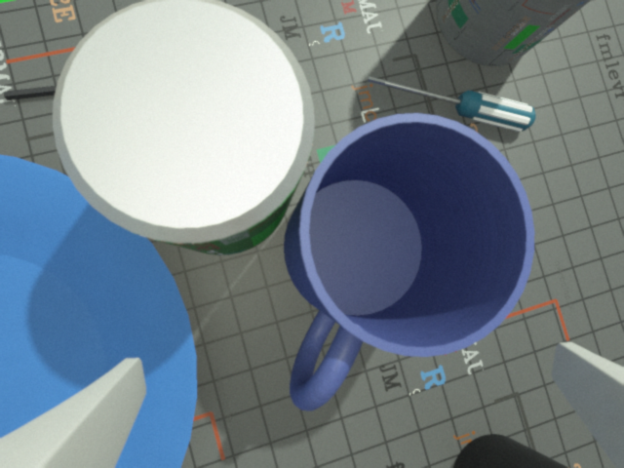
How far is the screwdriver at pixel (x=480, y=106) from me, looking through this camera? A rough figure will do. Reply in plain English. I'd say 0.23 metres.
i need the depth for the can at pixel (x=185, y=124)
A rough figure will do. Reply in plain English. The depth is 0.11 metres.
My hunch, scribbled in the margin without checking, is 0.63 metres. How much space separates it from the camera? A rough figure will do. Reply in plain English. About 0.11 metres.
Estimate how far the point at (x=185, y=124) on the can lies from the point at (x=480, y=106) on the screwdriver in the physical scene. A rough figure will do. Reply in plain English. It comes to 0.18 metres.
